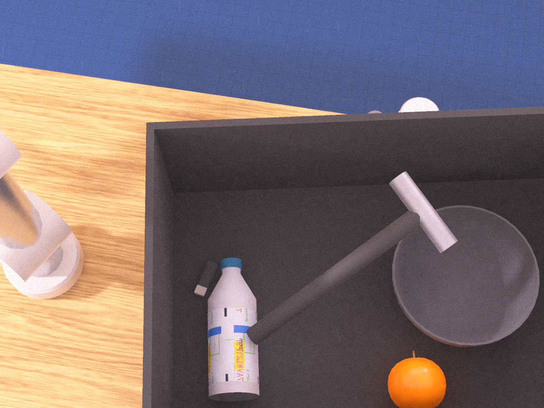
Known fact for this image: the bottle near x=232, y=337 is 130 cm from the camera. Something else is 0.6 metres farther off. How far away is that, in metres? 1.9 metres
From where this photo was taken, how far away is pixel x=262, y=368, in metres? 1.35 metres
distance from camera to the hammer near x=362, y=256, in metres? 1.24 metres
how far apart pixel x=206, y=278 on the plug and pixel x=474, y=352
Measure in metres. 0.41 metres
